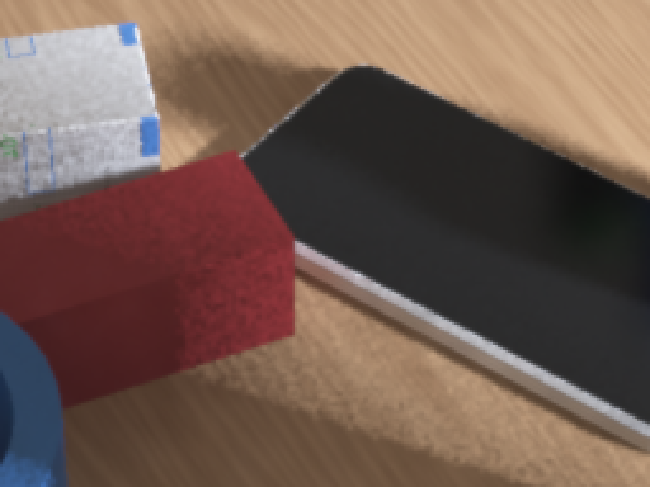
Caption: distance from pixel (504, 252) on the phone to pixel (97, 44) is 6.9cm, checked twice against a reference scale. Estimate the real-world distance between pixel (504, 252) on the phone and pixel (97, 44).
6.9cm
